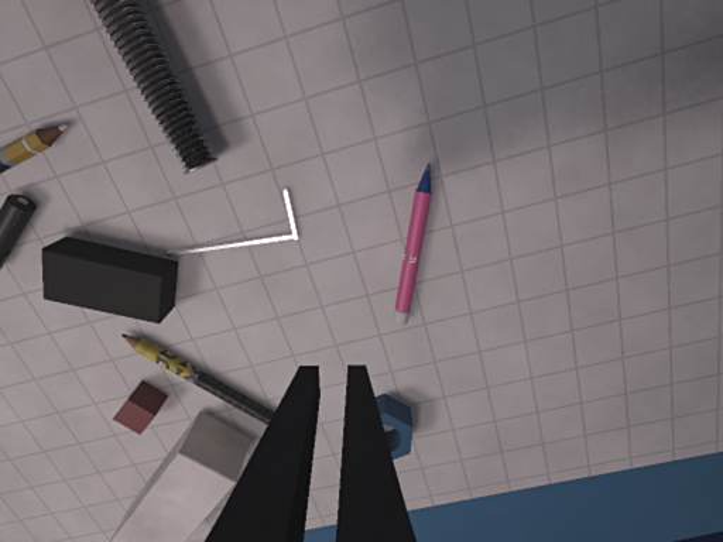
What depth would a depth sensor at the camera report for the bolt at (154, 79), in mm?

212

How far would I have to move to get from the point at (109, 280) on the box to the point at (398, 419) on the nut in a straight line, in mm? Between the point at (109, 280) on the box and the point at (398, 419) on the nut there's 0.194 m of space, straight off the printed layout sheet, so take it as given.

194

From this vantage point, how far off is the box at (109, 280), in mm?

250

